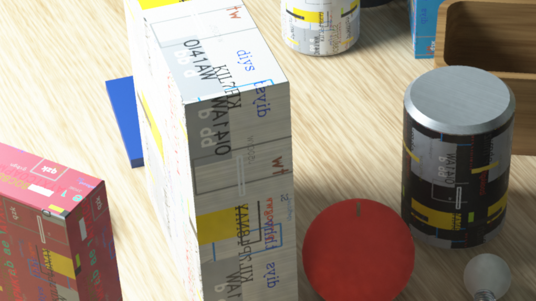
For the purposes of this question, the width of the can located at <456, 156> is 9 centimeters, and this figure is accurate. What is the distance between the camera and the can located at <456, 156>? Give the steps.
Physical span ≈ 9.0 cm (your figure)
Opposite edges: (402, 153), (510, 162)
Span in pixels = √((510 − 402)² + (162 − 153)²) = 108 px
Focal length ≈ 1330 px
Depth = focal length × physical span ÷ span in pixels = 1330 × 9.0 ÷ 108 = 110.8 cm
